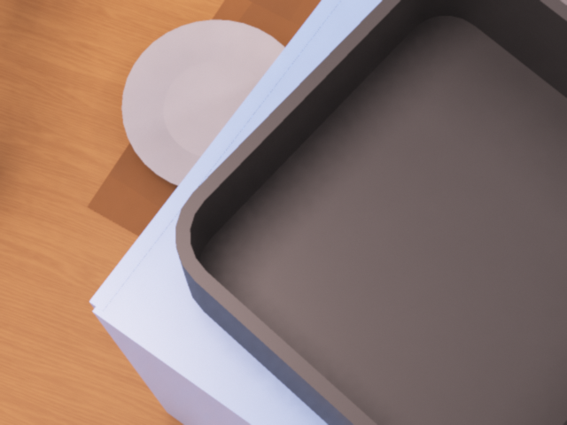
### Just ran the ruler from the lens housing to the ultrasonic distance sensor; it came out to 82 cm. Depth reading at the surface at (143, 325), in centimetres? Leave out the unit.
64.3

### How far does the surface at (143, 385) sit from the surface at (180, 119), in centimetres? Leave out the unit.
29.6

